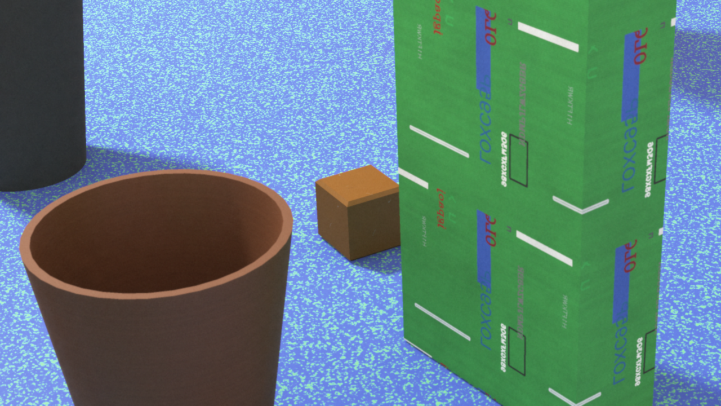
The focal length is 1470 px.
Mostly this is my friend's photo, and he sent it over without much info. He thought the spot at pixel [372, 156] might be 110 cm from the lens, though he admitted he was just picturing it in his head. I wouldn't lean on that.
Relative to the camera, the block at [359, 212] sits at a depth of 56 cm.
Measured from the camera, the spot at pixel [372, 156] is 65 cm away.
